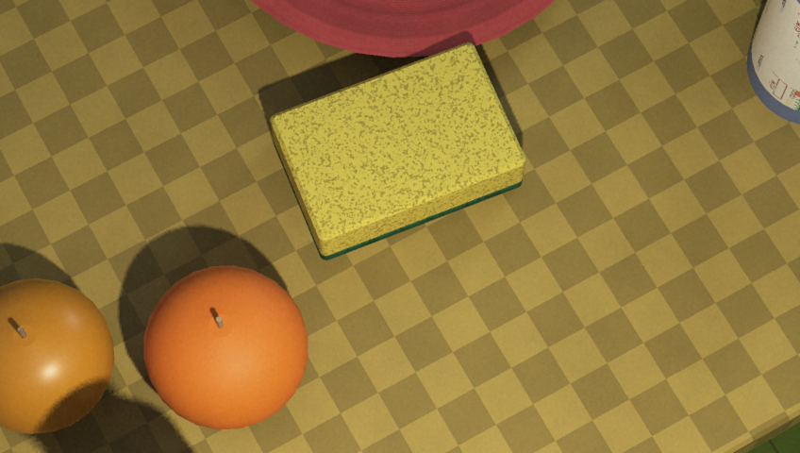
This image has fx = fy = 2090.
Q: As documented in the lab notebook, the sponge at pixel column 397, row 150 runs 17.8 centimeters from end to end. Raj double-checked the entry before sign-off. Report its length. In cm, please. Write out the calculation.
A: Real size: about 17.8 cm (as stated)
There's nothing to calculate: the length is 17.8 cm.
